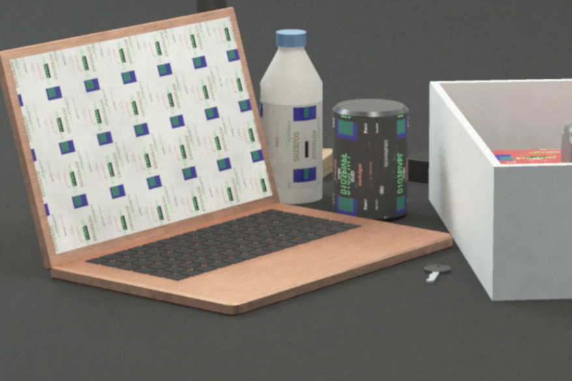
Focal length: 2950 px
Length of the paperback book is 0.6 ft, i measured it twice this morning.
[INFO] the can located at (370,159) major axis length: 0.4 ft
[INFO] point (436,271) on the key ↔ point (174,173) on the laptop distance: 0.9 ft
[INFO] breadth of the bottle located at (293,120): 0.2 ft
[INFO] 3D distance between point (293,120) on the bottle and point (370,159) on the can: 0.4 ft
